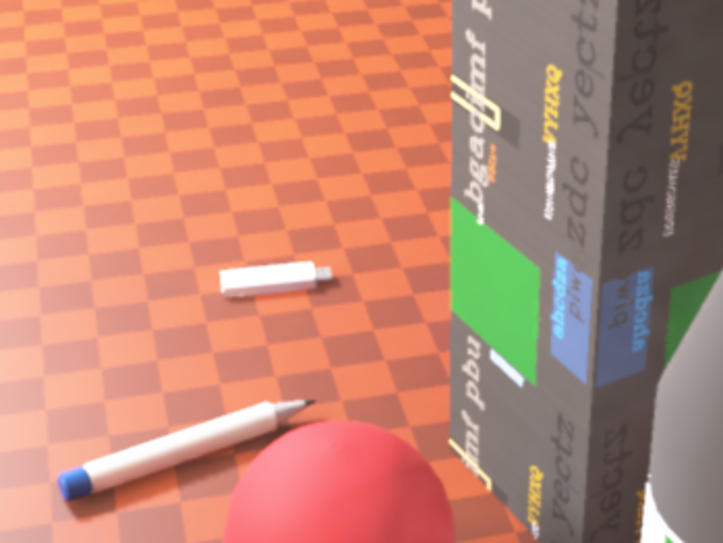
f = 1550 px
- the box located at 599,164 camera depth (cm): 40.4
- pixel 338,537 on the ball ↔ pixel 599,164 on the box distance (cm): 12.2
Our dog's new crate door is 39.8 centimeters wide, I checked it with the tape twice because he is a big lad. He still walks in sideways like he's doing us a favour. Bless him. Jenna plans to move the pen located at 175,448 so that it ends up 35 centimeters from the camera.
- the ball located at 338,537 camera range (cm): 42.1
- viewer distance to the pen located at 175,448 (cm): 53.1
